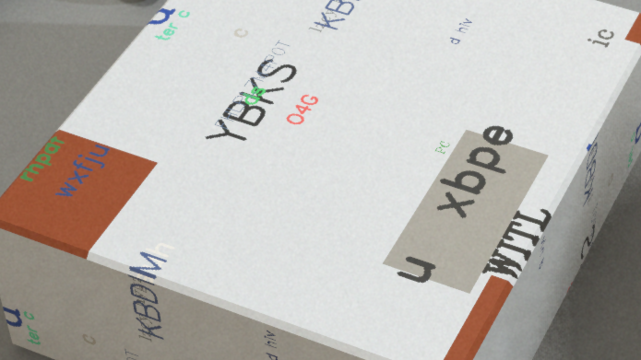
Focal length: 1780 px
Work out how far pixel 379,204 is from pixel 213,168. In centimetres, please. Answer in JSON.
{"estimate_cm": 2.4}
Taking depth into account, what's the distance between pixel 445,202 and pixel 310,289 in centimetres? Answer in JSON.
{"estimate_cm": 2.4}
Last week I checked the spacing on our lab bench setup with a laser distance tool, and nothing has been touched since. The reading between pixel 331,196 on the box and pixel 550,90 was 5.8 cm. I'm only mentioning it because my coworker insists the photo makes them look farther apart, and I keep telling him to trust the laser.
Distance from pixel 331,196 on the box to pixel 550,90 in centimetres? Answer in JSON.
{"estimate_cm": 5.8}
